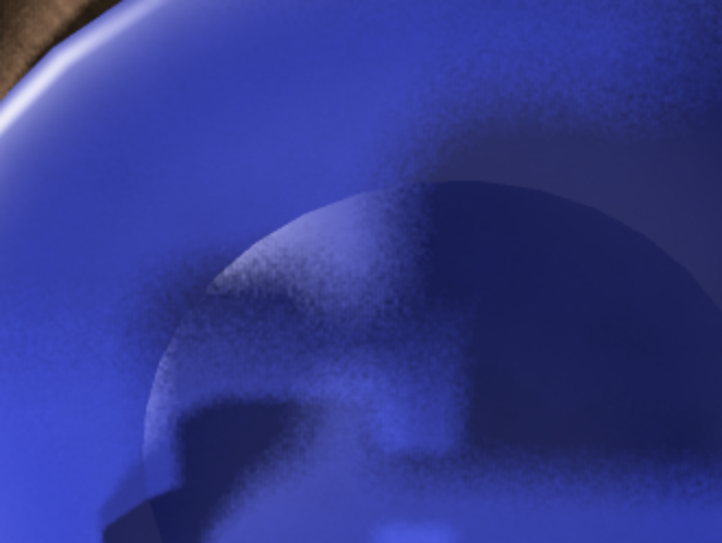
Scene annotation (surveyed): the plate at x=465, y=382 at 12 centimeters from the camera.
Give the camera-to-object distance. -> 12 centimeters.
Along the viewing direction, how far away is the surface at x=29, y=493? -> 12 centimeters.
